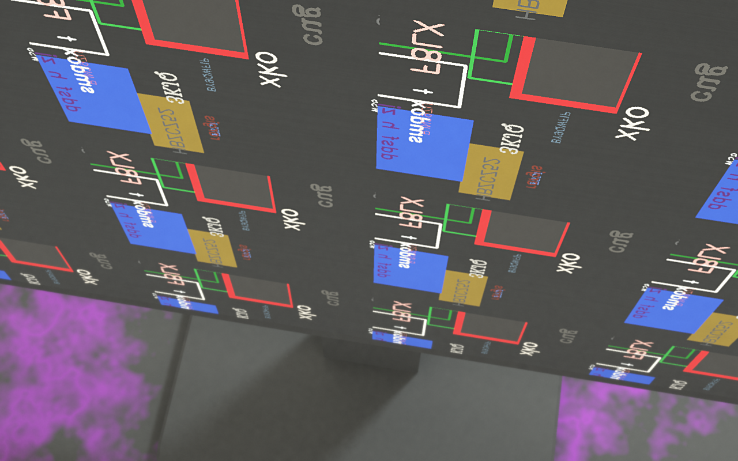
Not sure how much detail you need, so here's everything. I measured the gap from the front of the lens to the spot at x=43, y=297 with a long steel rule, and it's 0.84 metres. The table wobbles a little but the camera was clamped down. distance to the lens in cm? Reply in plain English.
84 cm.
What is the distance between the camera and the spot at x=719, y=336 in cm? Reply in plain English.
The camera is 59.7 cm from the spot at x=719, y=336.
